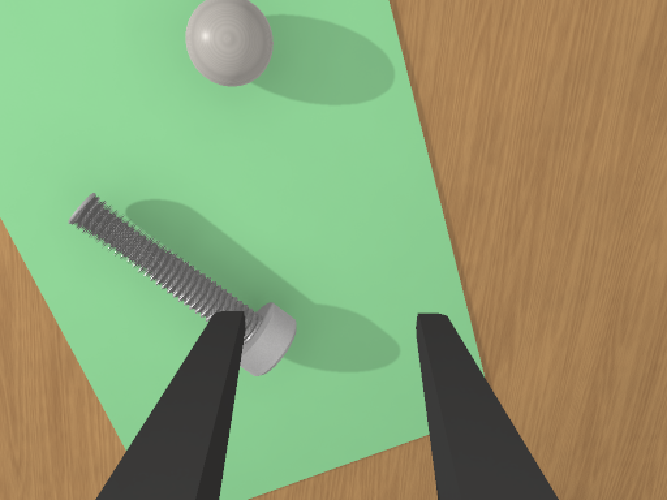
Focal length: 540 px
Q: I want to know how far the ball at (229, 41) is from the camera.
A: 9.2 inches
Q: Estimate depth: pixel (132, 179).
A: 11.2 inches
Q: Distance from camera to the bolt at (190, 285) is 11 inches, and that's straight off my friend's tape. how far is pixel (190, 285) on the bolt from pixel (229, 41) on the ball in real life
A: 4.8 inches
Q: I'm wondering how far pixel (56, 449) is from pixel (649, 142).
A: 15.6 inches
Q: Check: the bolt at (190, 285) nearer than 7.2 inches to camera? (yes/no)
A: No
